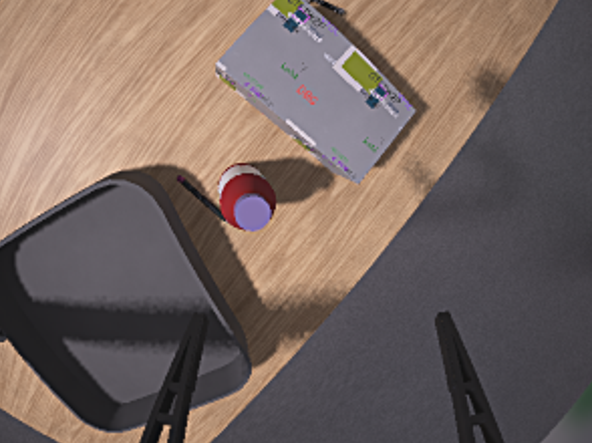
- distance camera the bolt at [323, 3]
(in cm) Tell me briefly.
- Around 34 cm.
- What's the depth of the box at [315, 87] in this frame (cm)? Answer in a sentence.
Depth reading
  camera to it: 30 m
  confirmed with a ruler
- It looks closer to 30 cm, so I'd double-check that 30 m.
